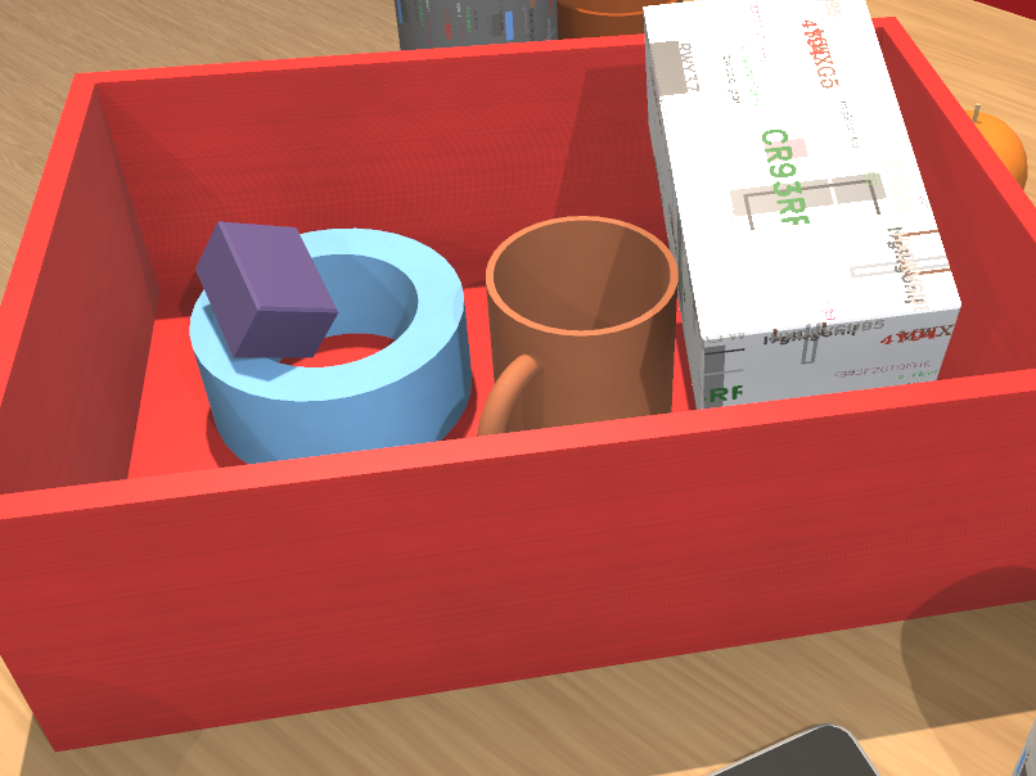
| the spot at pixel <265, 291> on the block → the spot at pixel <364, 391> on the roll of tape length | 5.6 centimetres |
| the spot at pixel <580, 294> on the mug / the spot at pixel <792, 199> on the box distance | 12.7 centimetres |
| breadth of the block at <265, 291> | 4.4 centimetres |
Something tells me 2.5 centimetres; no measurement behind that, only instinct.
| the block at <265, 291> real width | 4.4 centimetres |
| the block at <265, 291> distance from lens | 48.7 centimetres |
